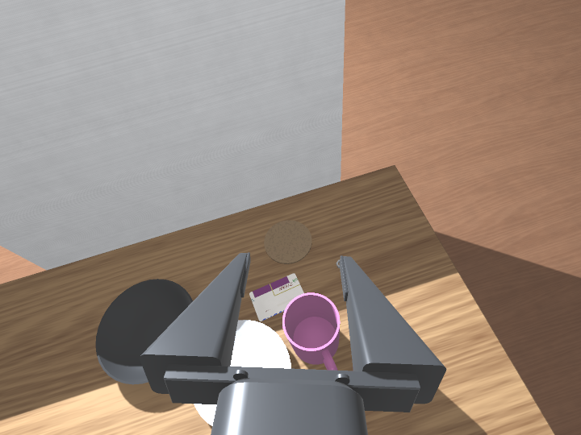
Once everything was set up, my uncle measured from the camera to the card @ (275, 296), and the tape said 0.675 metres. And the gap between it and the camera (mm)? 675 mm
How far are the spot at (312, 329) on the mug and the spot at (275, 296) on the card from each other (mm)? around 96 mm
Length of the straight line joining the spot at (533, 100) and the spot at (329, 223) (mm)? around 1717 mm
